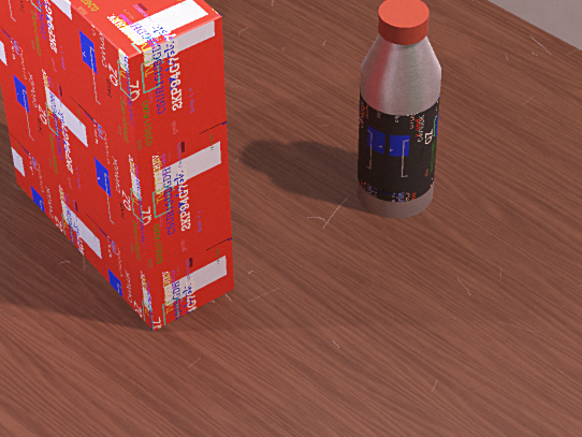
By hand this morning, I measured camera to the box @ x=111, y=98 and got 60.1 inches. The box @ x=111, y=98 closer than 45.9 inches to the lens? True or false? false
